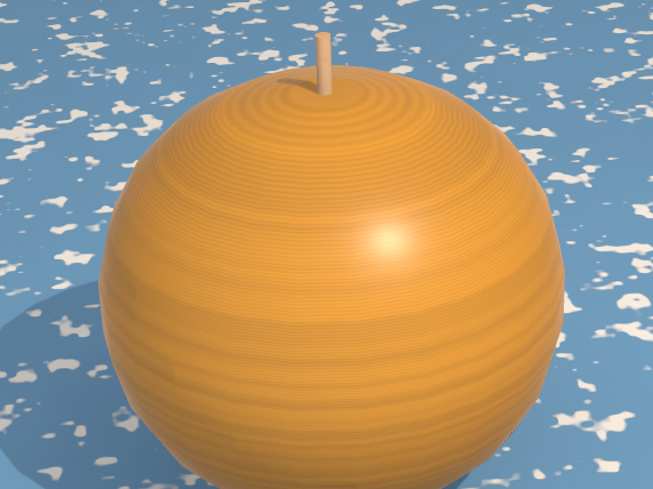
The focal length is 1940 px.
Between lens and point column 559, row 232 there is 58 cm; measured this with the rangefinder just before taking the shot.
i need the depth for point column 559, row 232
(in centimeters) 58 cm.
